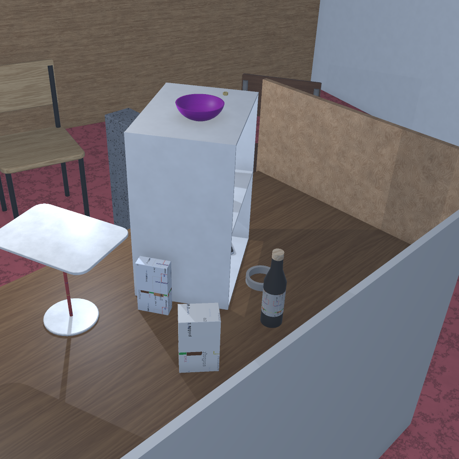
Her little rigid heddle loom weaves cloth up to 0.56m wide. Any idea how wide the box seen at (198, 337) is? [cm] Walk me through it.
Depth ≈ 135.8 cm
Edge pixels: (178, 337), (220, 337)
Size in pixels = 220 − 178 = 42 px
Focal length ≈ 580 px
Real size = depth × size in pixels / focal length = 135.8 × 42 / 580 = 9.8 cm
